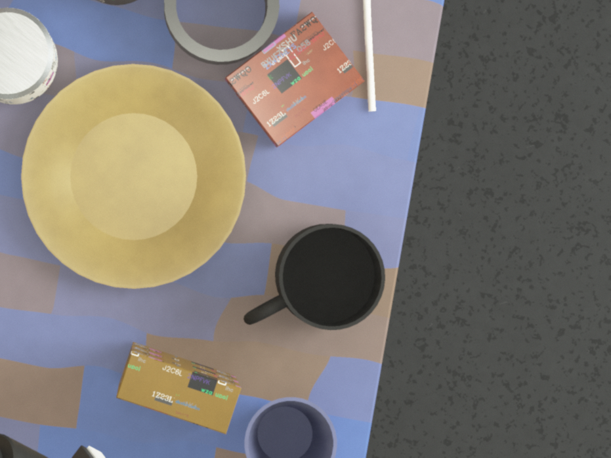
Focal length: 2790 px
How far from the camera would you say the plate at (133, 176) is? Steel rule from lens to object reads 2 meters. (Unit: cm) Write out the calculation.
Depth ≈ 200.0 cm (given)
There's nothing to calculate: the depth is 200.0 cm.
